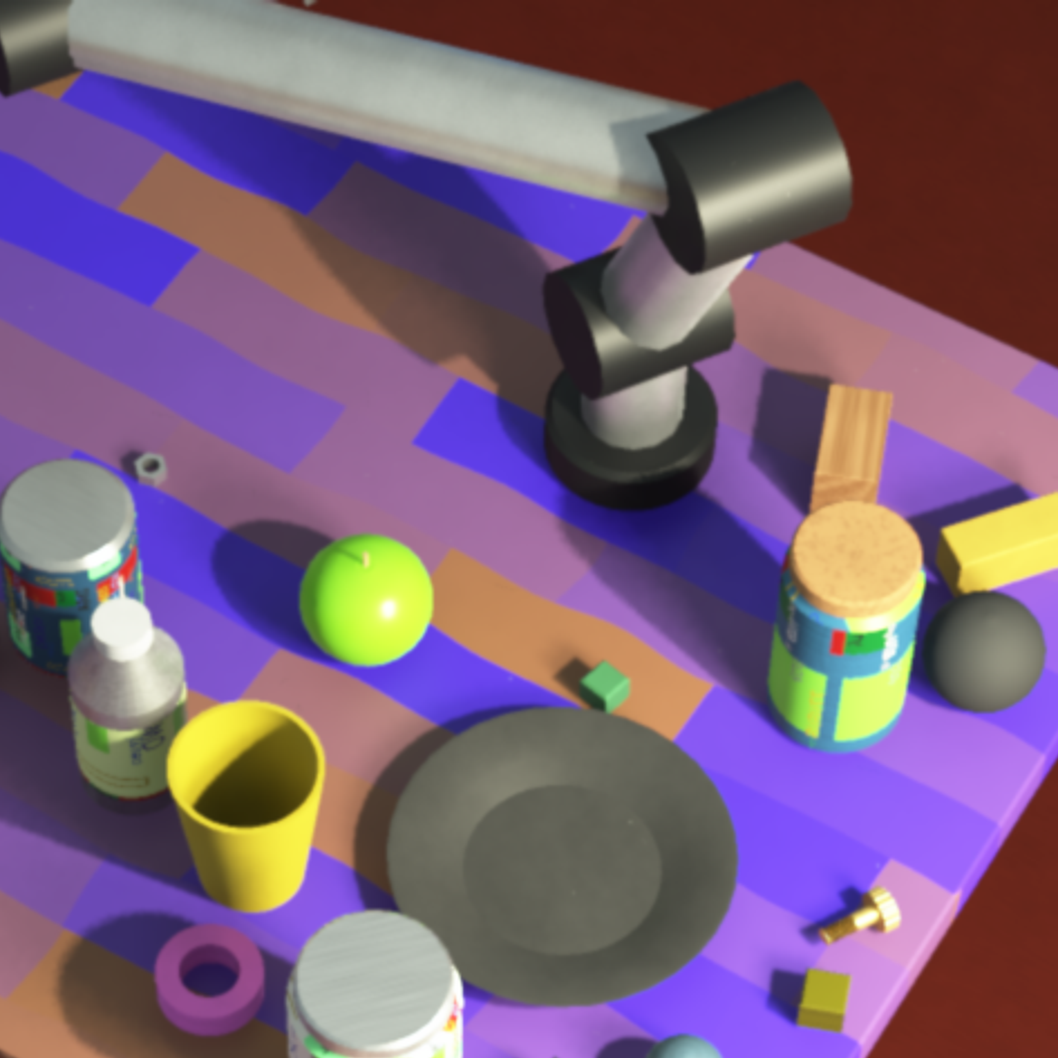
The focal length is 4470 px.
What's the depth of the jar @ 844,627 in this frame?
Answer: around 2.31 m
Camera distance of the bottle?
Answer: around 2.31 m
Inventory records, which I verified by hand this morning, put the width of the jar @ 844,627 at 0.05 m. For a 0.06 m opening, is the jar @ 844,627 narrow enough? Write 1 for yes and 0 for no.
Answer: 1
